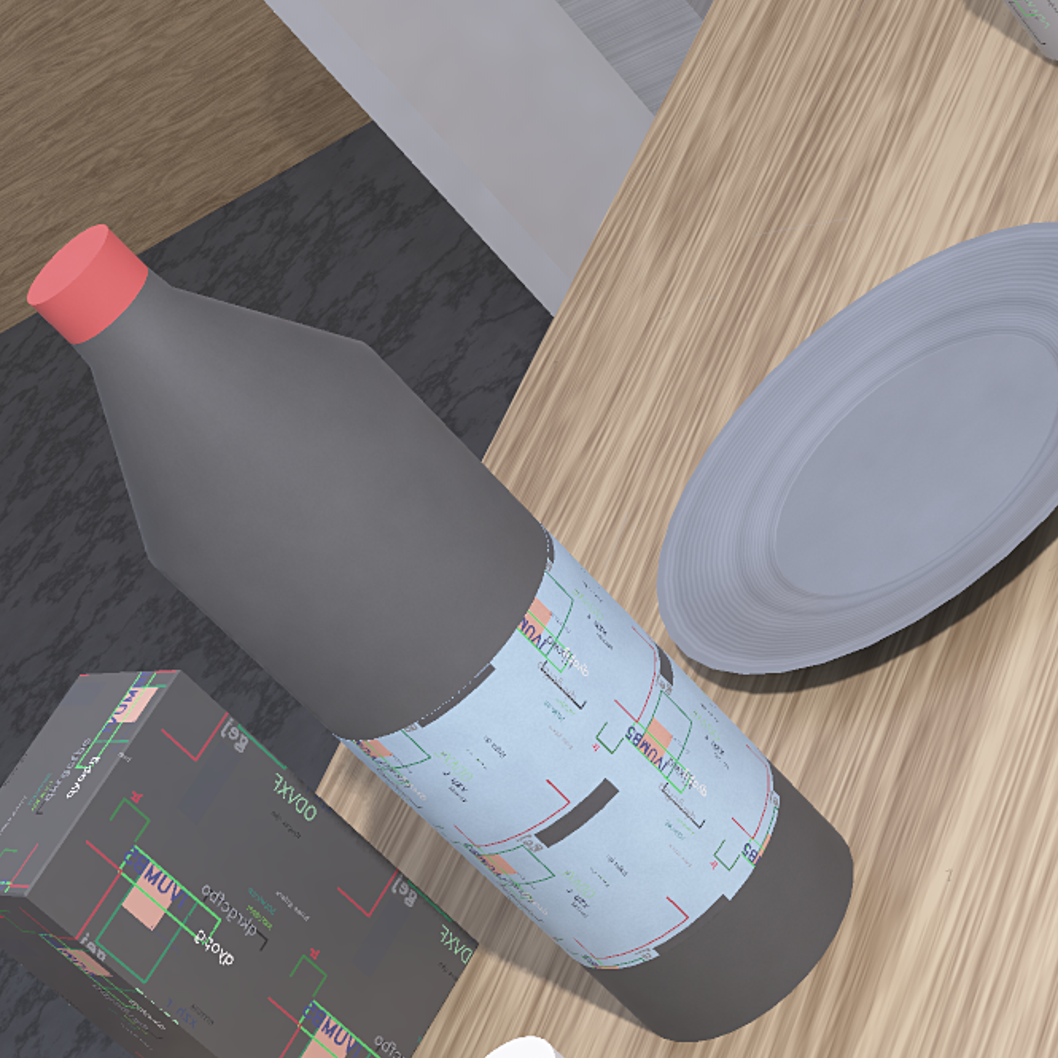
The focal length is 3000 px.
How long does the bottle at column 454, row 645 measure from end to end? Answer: About 31.7 centimeters, I think.
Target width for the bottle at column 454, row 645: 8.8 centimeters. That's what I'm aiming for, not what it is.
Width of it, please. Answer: My estimate is 8.5 centimeters.
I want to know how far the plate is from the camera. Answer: I'd say 109.1 centimeters.
